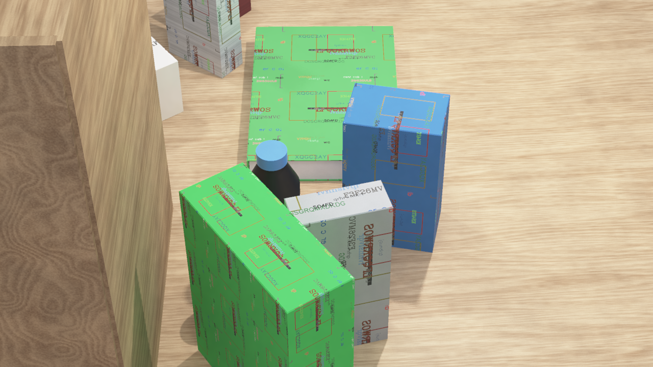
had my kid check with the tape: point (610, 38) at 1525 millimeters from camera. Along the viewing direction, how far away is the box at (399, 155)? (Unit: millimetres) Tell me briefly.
1175 millimeters from the camera.
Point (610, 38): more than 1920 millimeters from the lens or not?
no
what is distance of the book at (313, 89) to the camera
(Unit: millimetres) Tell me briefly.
1405 millimeters.
